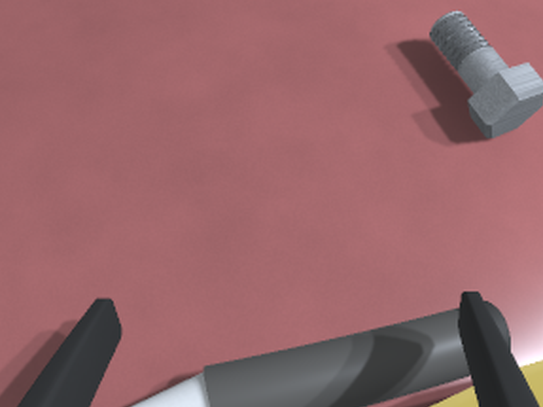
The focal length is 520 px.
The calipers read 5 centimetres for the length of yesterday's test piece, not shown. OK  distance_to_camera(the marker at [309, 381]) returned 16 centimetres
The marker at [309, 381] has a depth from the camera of 16 centimetres.
